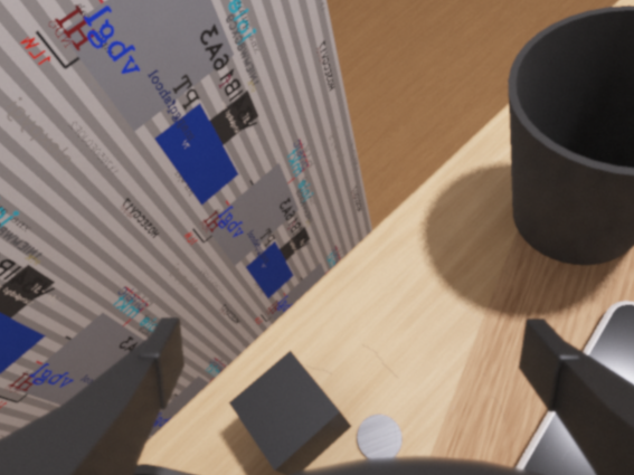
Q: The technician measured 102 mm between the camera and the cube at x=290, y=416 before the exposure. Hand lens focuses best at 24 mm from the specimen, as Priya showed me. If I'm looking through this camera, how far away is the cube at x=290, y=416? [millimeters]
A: 102 mm
